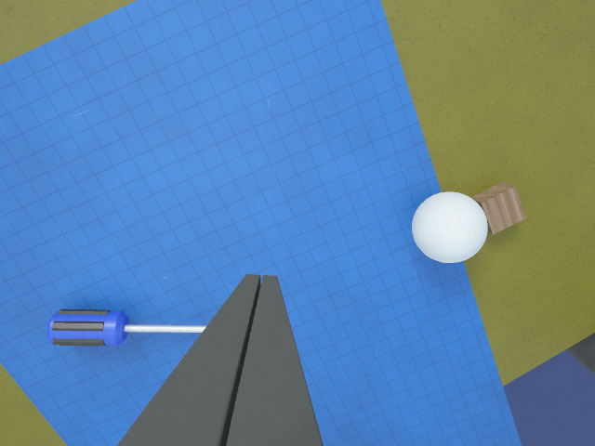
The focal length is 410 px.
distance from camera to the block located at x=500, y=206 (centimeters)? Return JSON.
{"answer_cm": 25.6}
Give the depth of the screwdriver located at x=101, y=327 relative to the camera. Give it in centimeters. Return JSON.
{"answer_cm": 25.3}
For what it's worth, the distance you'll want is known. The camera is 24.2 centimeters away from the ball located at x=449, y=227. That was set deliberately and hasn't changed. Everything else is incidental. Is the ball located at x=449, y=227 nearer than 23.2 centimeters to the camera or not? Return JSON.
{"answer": false}
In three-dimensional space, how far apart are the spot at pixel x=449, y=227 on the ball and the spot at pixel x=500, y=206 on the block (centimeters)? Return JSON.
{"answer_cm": 5.5}
